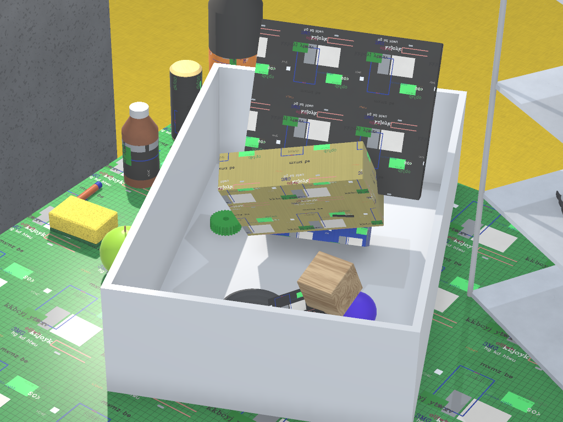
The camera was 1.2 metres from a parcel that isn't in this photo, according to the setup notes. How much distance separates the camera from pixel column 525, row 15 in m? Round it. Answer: Approximately 4.6 metres.
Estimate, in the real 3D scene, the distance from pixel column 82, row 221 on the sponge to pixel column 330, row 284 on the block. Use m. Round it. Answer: Approximately 0.5 metres.
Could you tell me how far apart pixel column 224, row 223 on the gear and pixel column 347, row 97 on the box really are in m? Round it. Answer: Approximately 0.3 metres.
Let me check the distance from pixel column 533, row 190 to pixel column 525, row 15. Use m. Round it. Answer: Approximately 2.8 metres.
